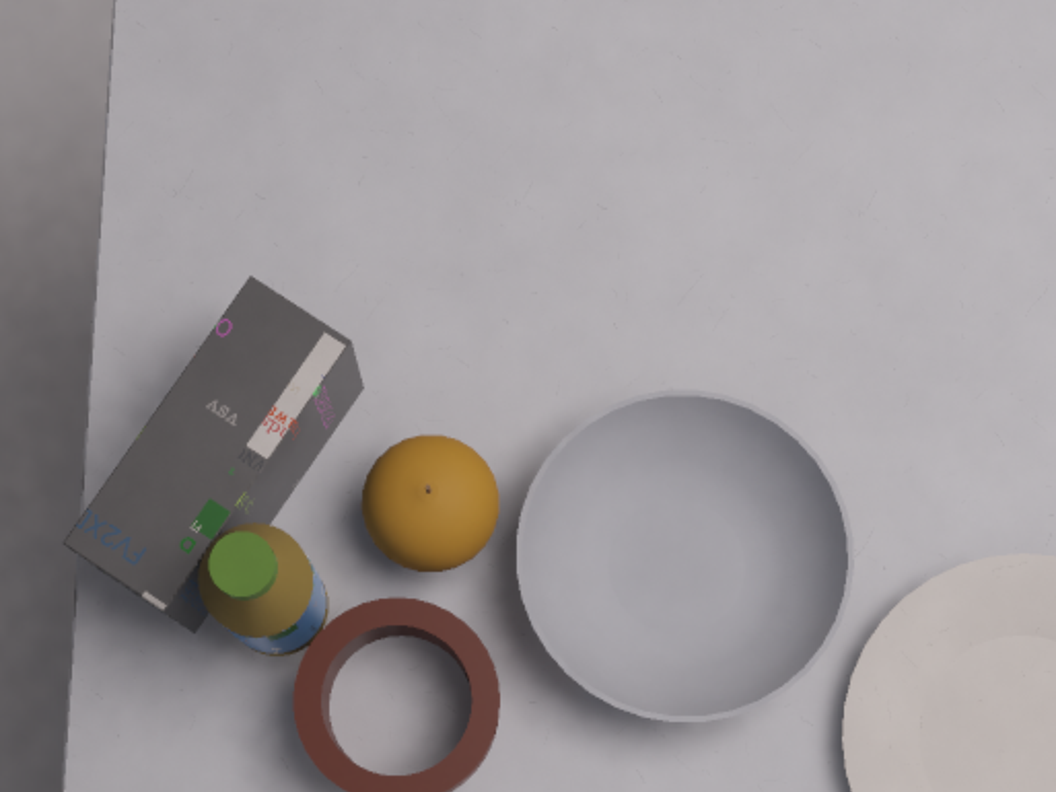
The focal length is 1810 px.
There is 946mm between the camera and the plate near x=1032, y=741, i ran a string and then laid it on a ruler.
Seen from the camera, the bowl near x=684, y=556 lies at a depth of 962mm.
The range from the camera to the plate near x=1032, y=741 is 946mm.
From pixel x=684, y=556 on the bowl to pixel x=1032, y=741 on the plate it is 205mm.
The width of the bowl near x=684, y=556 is 171mm.
